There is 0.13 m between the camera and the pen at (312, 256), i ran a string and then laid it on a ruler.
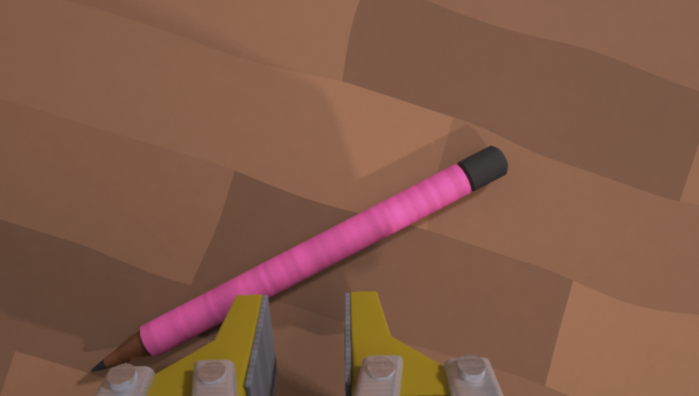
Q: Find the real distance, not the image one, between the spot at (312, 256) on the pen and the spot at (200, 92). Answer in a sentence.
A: The direct distance between the spot at (312, 256) on the pen and the spot at (200, 92) works out to 0.05 m.
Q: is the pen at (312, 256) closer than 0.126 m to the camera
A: no
